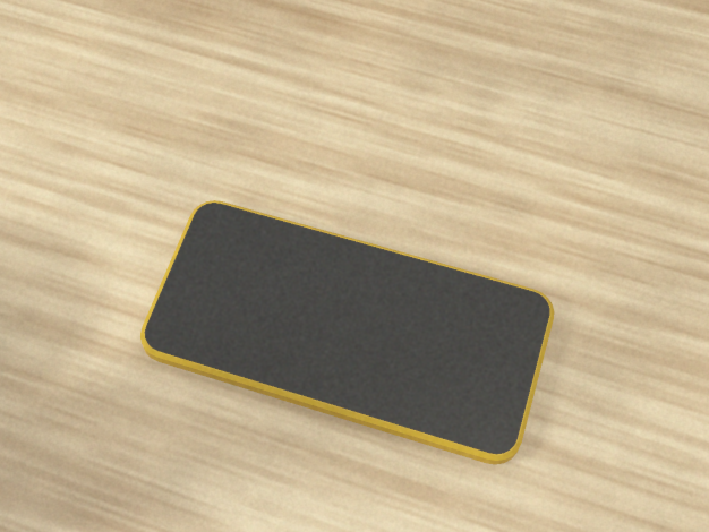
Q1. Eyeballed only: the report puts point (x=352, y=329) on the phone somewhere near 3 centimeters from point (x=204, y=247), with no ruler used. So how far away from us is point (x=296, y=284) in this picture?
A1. Around 45.8 centimeters.

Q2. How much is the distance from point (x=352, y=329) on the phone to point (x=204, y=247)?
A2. Straight line: 7.2 centimeters.

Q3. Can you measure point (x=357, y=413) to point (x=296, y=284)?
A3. 6 centimeters or so.

